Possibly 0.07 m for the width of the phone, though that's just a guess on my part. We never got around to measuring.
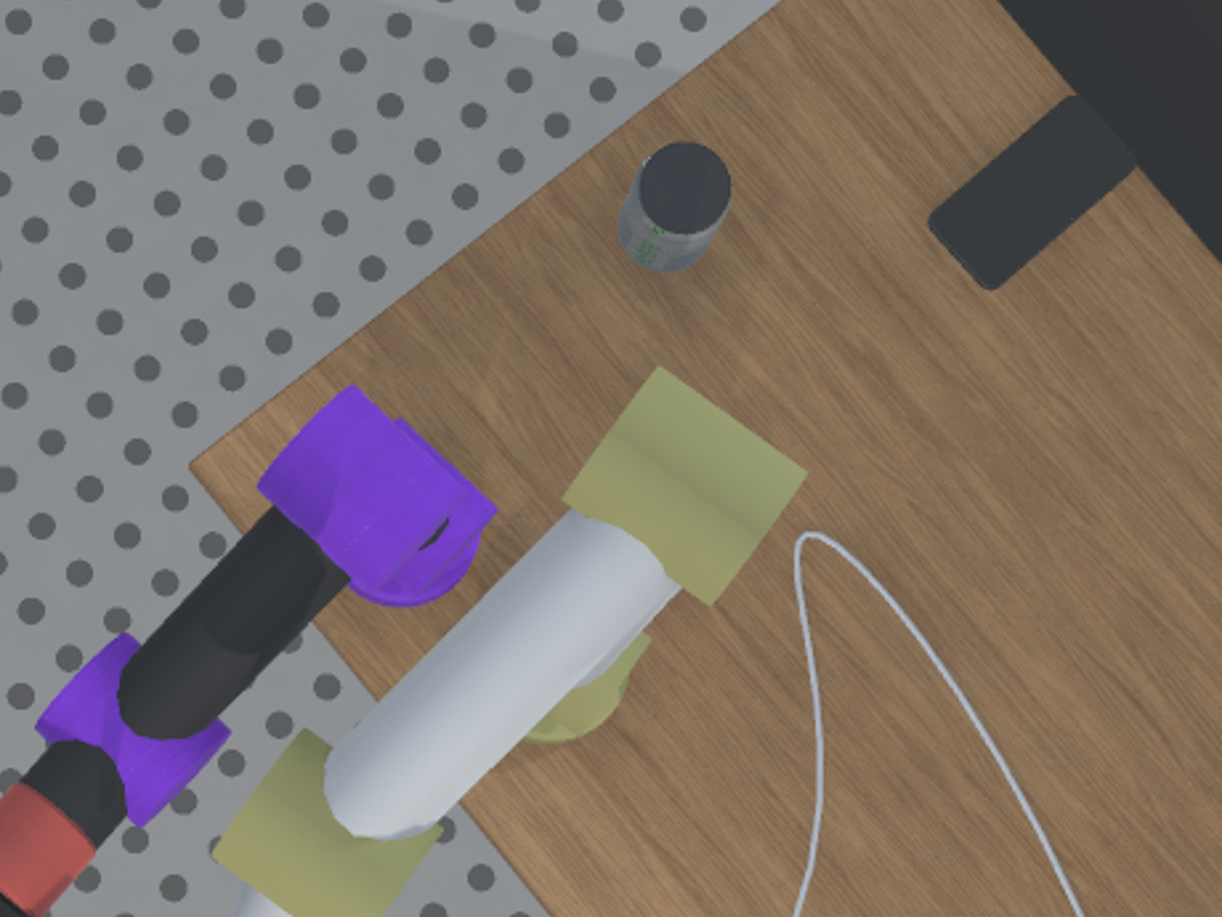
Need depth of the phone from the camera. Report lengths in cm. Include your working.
Physical span ~ 7.1 cm
Edges: (999, 154), (1065, 230)
Span in pixels = sqrt((1065 - 999)**2 + (230 - 154)**2) = 101 px
Focal length ~ 3550 px
Distance = focal length * physical span / span in pixels = 3550 * 7.1 / 101 = 249.6 cm
